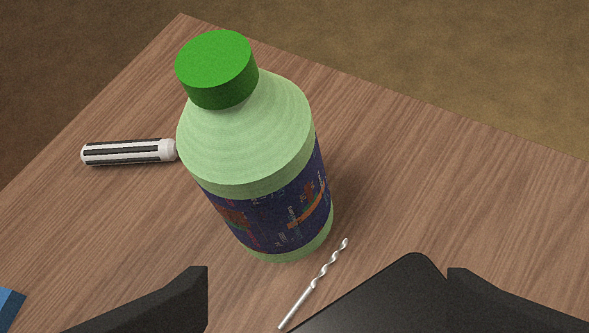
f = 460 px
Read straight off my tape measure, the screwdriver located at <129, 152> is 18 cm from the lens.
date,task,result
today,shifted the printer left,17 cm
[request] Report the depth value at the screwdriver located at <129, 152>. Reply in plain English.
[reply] That's 18 cm.
